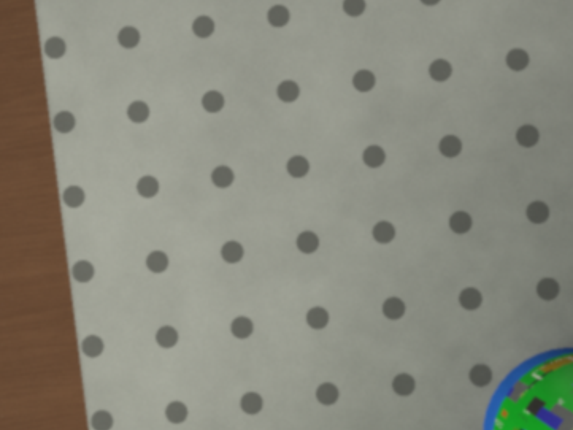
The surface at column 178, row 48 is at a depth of 11.7 in.
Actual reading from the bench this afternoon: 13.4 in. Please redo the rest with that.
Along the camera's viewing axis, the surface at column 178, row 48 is 13.4 in out.
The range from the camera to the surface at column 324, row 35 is 13.3 in.
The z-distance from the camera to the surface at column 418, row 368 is 13 in.
